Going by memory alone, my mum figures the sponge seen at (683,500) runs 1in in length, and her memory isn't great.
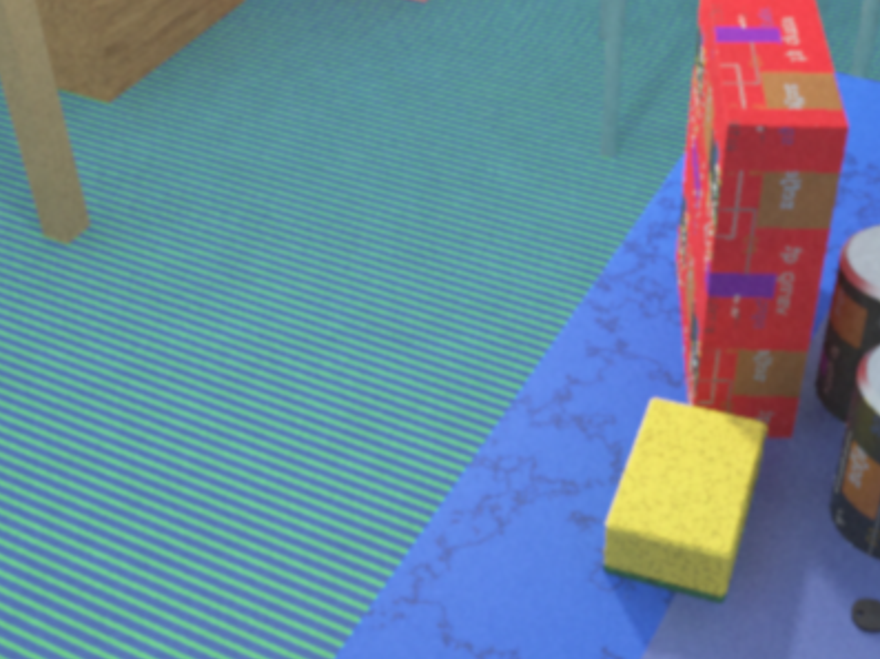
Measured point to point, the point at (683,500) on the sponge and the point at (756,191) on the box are 7in apart.
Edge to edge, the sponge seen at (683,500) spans 3in.
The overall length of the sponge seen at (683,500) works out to 4in.
